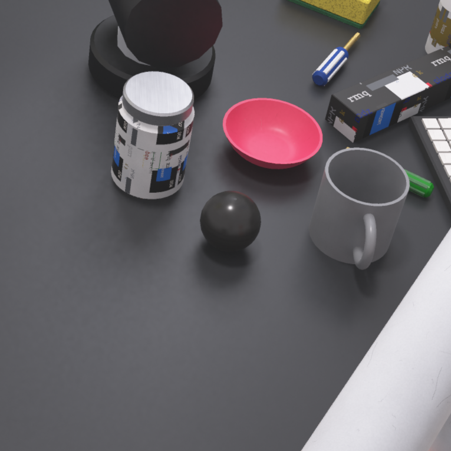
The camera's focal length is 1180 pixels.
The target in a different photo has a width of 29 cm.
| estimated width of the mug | 8 cm |
